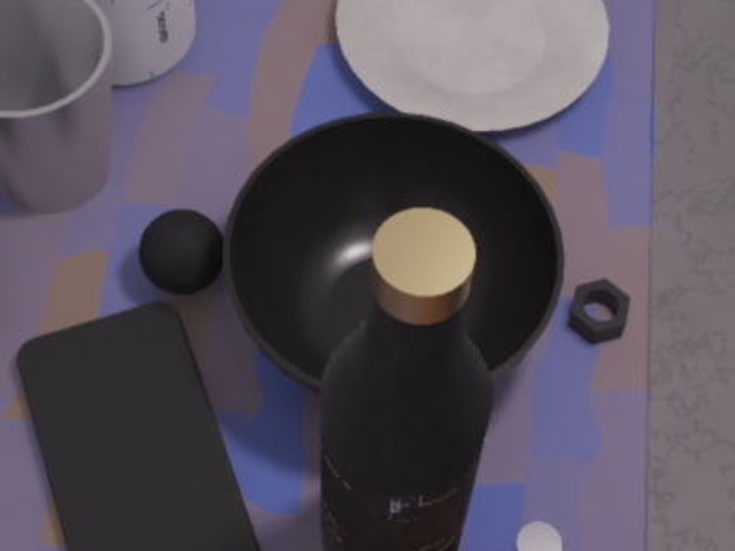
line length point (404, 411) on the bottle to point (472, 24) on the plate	345mm.
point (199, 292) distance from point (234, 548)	130mm.
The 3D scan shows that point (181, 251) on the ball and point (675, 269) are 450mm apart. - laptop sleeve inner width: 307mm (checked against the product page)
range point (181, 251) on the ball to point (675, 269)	450mm.
